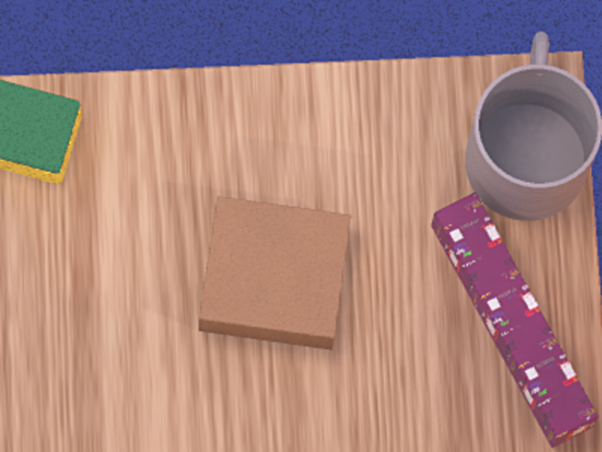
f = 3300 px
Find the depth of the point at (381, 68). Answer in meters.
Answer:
2.47
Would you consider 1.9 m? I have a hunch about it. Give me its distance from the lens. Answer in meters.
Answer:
2.47
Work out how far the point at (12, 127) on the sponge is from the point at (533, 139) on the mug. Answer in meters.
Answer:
0.39
